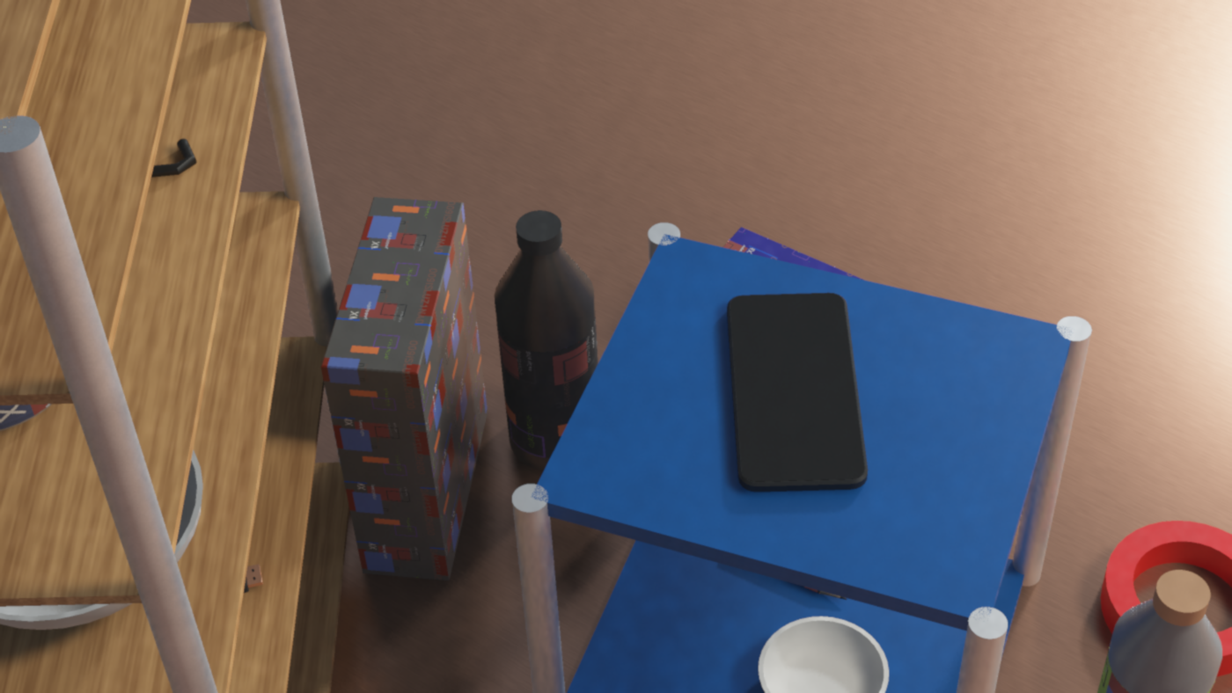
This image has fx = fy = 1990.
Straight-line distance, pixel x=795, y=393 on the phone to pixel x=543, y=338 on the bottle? About 24.5cm.
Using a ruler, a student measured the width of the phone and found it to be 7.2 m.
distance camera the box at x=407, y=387 The depth is 122.3cm.
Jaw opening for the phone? It looks closer to 7.2cm, so I'd double-check that 7.2 m.
